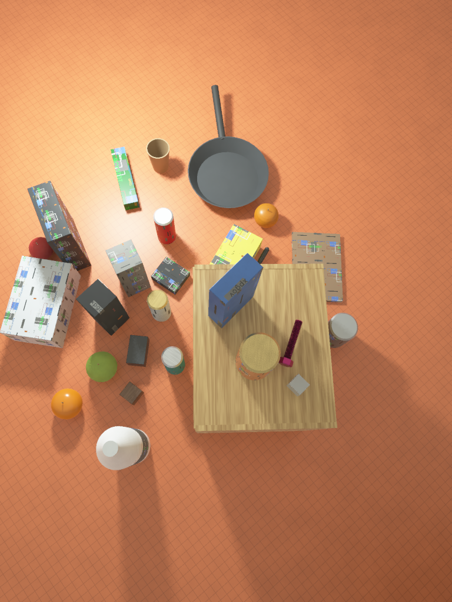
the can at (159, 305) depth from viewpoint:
119 centimetres
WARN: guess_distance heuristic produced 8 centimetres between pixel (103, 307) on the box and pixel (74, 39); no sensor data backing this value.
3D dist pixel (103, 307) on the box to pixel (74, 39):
101 centimetres
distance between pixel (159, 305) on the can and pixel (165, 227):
22 centimetres
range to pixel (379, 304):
136 centimetres
